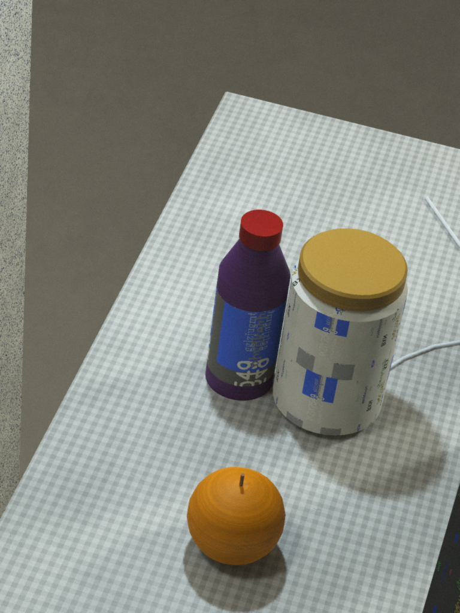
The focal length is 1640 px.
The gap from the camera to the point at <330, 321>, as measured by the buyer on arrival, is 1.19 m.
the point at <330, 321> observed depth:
1.19 m
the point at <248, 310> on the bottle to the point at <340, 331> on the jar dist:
0.08 m
